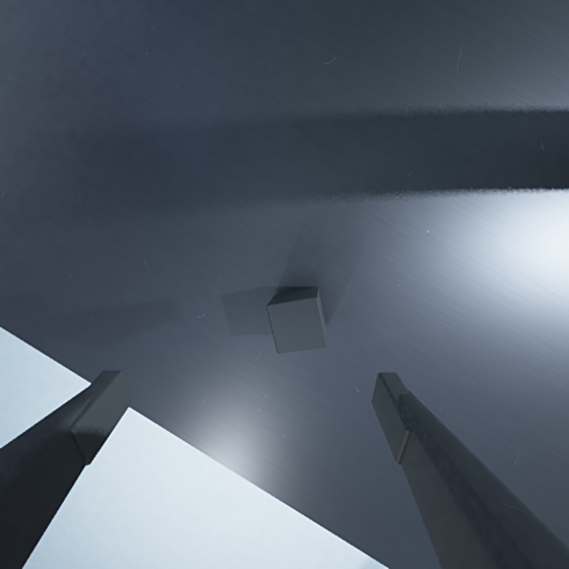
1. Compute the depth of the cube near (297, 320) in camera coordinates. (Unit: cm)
18.6
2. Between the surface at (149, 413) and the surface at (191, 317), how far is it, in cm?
13.2
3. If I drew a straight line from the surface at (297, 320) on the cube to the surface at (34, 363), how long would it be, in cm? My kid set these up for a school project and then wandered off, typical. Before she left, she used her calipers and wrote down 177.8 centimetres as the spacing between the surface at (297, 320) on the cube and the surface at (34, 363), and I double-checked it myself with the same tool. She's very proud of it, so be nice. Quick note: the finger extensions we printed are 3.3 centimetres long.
177.8
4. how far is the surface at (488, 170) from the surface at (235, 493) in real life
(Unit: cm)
164.3
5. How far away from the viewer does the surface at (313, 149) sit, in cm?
19.9
